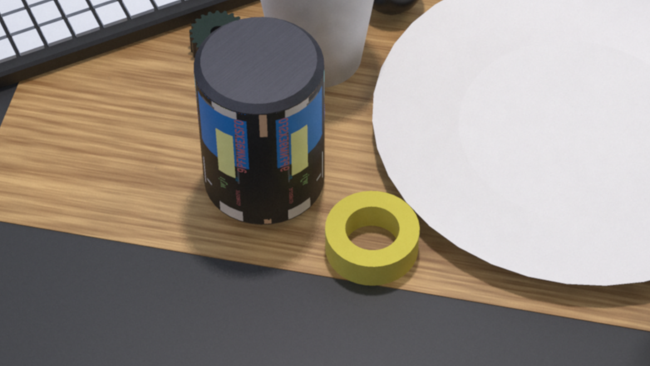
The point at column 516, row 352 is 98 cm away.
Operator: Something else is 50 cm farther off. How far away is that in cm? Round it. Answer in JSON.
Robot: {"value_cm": 148}
